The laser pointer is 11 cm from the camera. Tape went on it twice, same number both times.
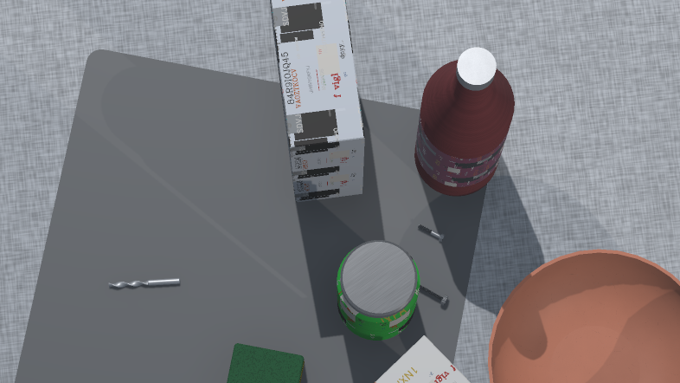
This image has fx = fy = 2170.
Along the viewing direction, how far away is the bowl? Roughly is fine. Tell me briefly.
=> It's about 192 cm away.
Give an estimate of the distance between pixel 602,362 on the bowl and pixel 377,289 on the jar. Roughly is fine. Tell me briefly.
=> Around 24 cm.
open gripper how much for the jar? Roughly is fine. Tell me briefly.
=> Just about 7 cm.
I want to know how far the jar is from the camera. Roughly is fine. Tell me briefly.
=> 181 cm, roughly.
